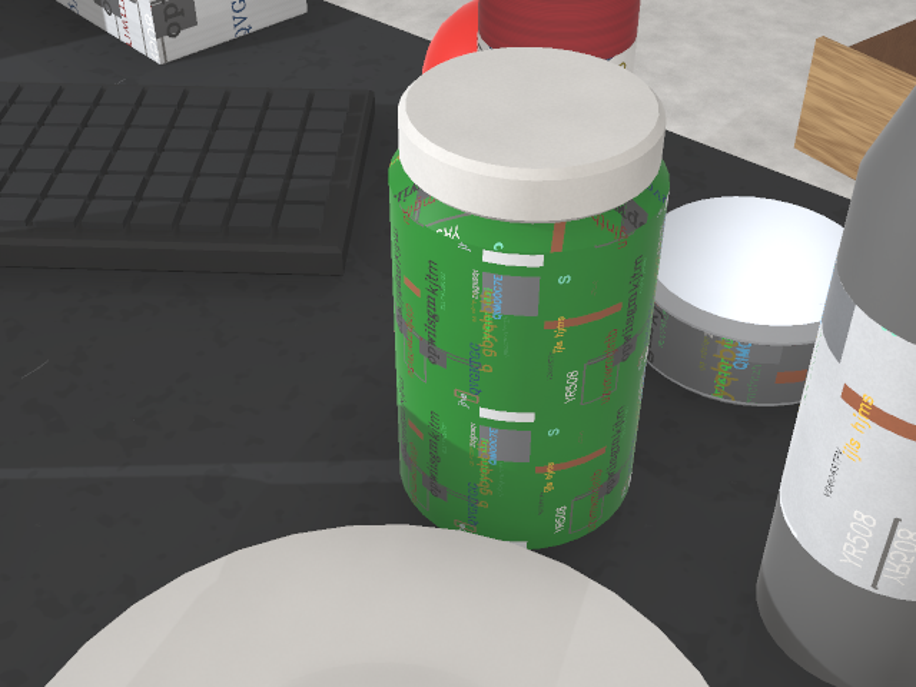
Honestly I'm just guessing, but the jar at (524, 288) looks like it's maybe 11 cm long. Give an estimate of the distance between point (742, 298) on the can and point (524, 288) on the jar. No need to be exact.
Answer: 13 cm.
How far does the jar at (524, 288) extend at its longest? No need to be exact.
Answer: 14 cm.
